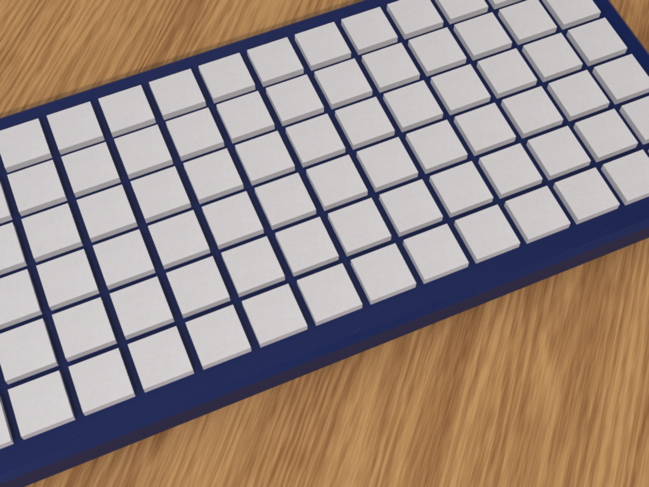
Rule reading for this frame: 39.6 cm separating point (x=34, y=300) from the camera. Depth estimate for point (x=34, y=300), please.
39.6 cm

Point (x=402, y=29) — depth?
46.5 cm

